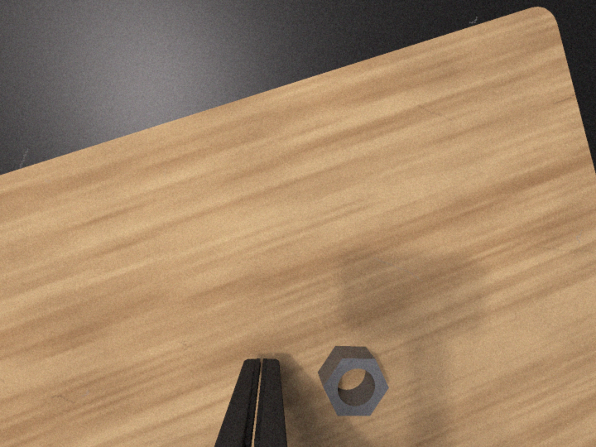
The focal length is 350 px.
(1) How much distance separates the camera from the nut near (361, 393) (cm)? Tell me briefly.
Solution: 16.1 centimeters.
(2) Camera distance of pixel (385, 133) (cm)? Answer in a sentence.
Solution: I'd estimate 16.2 centimeters.
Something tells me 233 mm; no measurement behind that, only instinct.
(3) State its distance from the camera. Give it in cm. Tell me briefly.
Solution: Roughly 16.2 centimeters from the viewpoint.
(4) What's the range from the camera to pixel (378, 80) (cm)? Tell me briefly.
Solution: Roughly 16 centimeters from the viewpoint.
